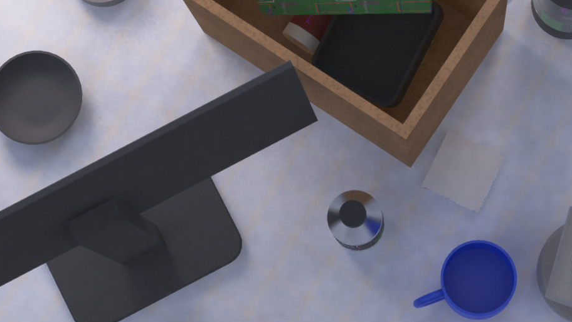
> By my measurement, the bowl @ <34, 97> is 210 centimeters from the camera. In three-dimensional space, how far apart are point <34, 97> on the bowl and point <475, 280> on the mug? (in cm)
56 centimeters
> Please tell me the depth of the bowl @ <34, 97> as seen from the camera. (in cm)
210 centimeters
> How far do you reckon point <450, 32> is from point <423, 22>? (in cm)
7 centimeters
